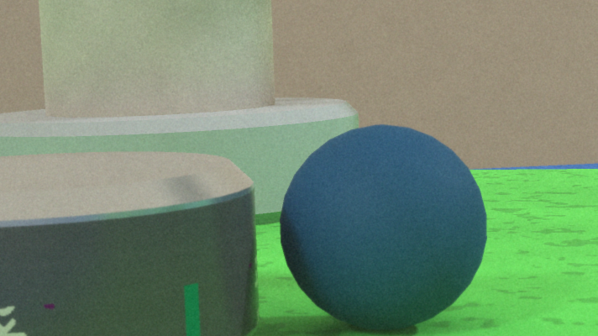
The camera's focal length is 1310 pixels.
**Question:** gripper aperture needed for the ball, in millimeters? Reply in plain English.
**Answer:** Measured across, the ball comes to 39 mm.

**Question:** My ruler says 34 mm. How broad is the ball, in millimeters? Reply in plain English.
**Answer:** The physical width of the ball comes out to 34 mm.

